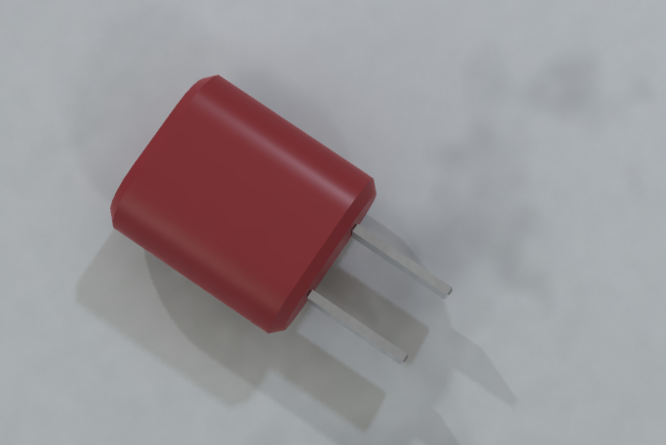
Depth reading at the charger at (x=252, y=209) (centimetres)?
24.3 centimeters
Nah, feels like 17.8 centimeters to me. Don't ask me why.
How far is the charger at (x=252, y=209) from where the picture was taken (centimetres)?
24.3 centimeters
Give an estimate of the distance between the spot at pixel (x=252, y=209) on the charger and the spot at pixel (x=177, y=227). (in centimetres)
1.2 centimeters
